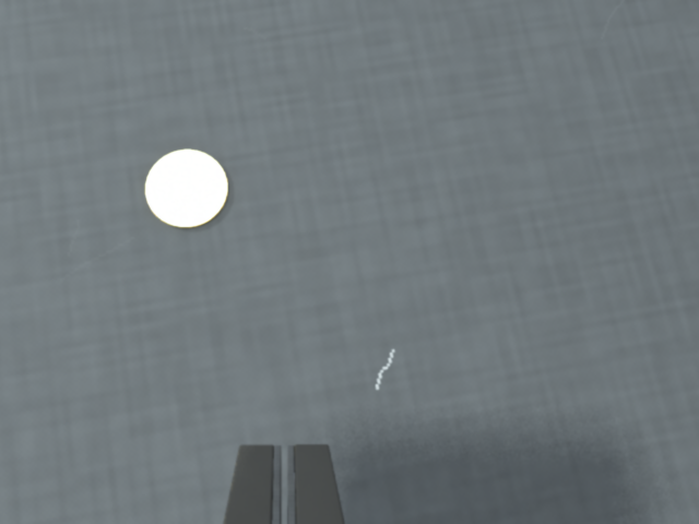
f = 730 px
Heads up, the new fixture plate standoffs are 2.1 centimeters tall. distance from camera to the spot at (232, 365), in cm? The camera is 21 centimeters from the spot at (232, 365).
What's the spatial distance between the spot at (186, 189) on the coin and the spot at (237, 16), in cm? I'd say 6.2 centimeters.
